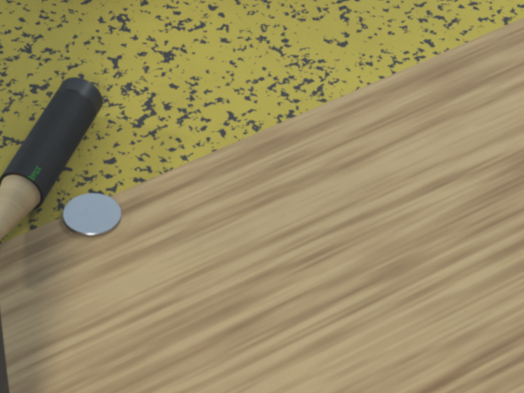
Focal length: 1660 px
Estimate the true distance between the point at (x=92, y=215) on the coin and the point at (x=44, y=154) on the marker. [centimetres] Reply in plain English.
The point at (x=92, y=215) on the coin and the point at (x=44, y=154) on the marker are 2.9 cm apart.

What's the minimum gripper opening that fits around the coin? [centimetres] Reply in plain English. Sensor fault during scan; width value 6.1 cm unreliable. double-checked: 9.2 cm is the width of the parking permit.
The true width of the coin is 2.1 cm.

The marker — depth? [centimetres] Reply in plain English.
The depth of the marker is 61.1 cm.

